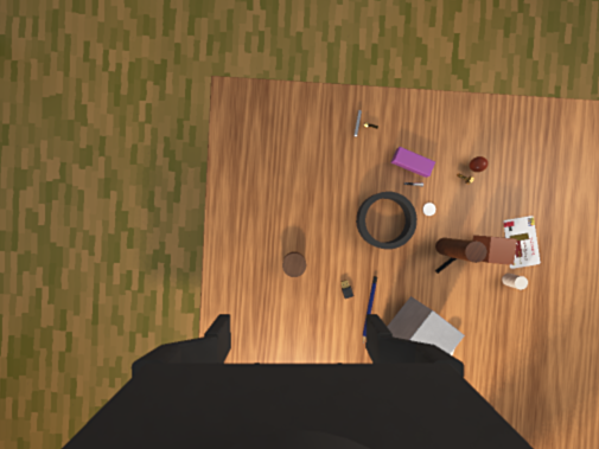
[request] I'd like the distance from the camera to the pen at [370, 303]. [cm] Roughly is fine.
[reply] 46
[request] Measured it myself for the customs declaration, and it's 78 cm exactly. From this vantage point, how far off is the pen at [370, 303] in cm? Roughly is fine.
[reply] 78
